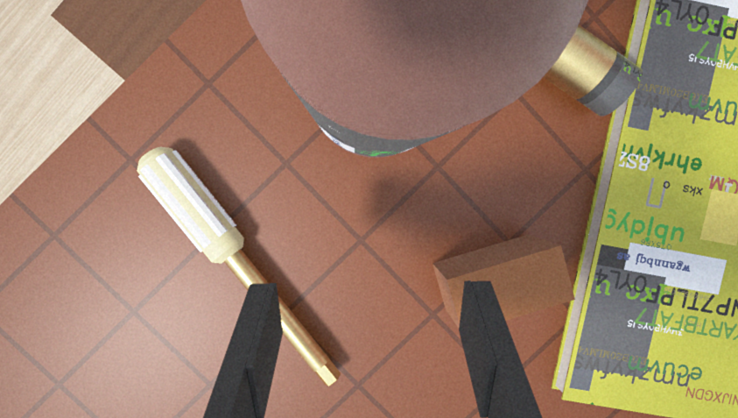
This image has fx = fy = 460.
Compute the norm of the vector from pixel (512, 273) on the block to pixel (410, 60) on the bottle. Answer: 0.15 m.
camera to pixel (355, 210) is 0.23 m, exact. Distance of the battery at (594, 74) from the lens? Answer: 0.2 m.
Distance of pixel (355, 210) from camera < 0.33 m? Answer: Yes.
